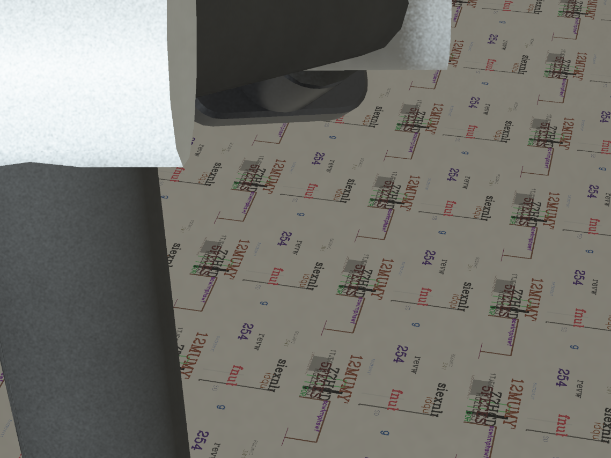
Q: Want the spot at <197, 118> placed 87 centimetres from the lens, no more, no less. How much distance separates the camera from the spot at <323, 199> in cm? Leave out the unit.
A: 258.8
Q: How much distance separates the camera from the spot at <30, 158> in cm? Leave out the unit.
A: 37.5
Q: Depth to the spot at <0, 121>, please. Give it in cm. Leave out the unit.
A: 36
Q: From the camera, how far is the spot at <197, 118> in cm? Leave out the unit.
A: 82.6
